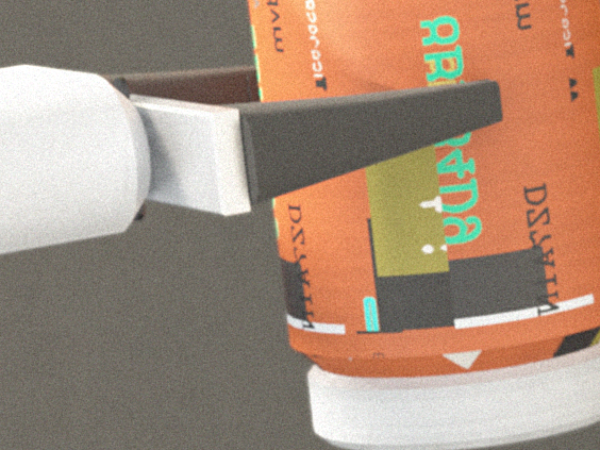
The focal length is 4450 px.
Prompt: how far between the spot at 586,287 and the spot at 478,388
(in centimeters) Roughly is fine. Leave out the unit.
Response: 3

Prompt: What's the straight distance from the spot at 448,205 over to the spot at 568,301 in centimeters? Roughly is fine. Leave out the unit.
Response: 3

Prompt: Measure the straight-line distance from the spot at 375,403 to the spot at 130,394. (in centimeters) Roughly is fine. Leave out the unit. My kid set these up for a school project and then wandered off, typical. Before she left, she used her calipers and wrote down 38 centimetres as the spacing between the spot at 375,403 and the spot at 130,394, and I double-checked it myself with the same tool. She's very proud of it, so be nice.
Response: 38

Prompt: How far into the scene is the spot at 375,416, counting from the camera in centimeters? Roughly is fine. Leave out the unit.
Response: 88

